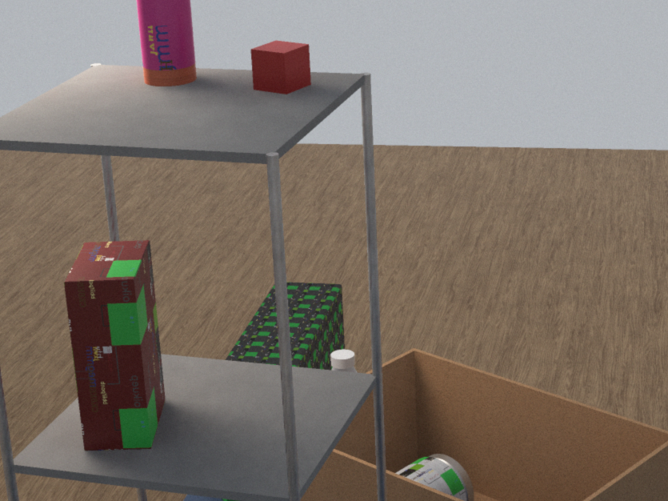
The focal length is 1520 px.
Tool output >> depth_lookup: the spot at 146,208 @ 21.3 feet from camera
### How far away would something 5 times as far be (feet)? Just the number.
106.5

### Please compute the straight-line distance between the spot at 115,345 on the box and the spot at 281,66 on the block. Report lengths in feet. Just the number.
1

